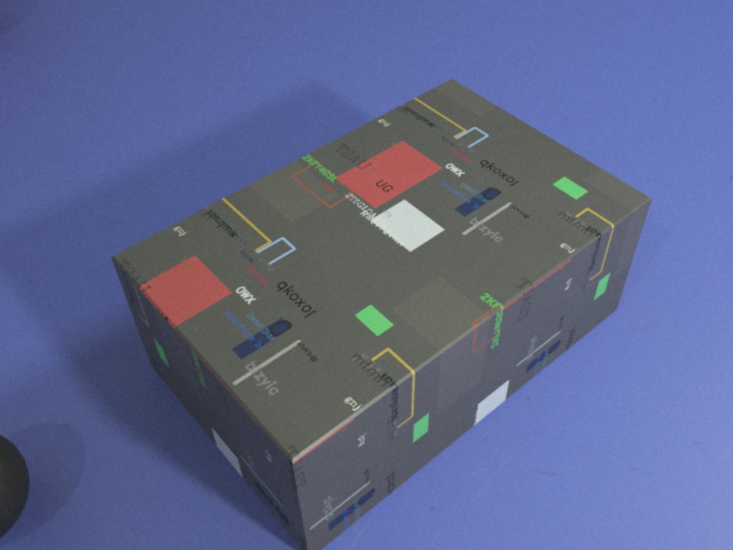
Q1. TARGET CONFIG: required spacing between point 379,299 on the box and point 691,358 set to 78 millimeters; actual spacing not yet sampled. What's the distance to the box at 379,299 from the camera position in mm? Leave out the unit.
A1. 254

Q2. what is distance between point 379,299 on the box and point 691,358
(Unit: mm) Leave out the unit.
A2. 141

